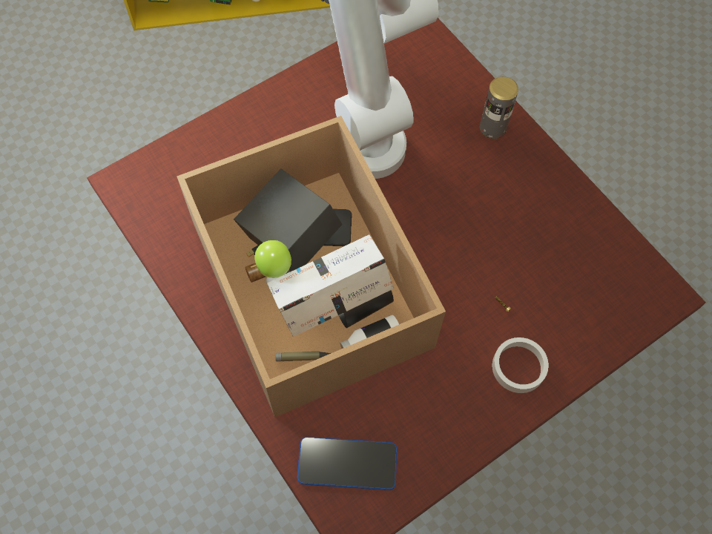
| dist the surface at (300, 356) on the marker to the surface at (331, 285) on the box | 0.5 feet. |
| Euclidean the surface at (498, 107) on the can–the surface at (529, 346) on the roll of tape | 1.5 feet. |
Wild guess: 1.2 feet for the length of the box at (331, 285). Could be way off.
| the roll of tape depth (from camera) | 4.7 feet. |
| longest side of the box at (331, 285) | 0.6 feet. |
